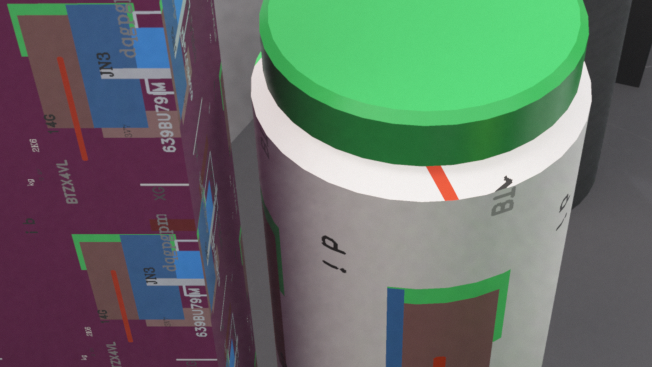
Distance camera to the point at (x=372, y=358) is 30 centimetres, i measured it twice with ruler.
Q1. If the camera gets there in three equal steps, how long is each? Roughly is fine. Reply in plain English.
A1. That would be 10 centimetres.

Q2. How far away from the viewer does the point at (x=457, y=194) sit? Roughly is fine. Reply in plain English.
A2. 25 centimetres from the camera.

